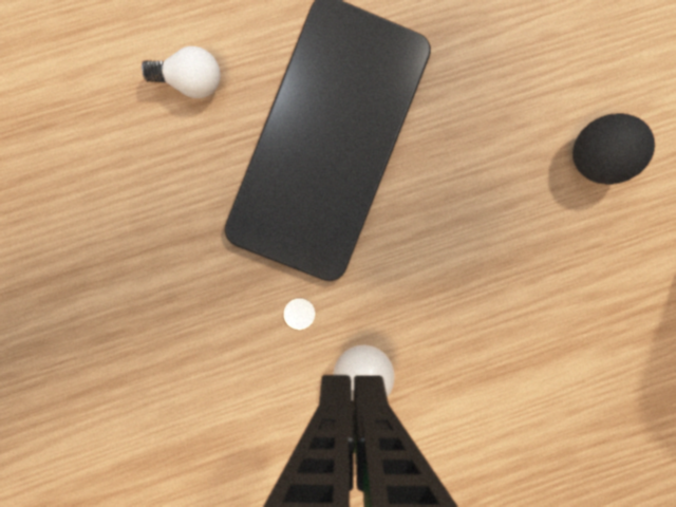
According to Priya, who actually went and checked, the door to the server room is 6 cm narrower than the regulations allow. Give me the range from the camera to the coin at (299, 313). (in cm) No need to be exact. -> 26 cm
